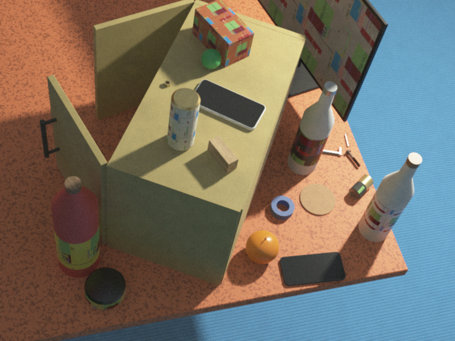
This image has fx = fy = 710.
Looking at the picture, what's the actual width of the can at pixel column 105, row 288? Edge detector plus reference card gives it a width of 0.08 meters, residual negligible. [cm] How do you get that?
Actual size = 8.0 cm (from the question)
Answer: 8.0 cm
